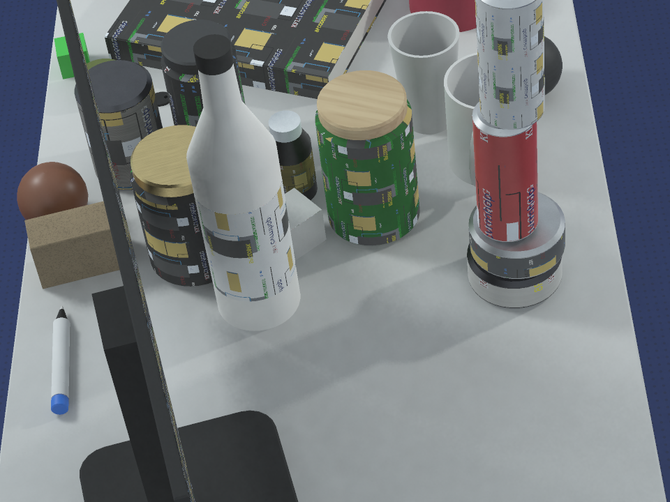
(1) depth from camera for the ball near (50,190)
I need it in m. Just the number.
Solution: 1.66
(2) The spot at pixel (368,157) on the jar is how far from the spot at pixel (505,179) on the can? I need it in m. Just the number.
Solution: 0.14
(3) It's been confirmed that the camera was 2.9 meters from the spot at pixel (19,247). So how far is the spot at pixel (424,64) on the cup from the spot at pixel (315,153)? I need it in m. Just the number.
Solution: 0.15
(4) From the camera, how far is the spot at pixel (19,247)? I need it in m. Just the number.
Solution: 2.9
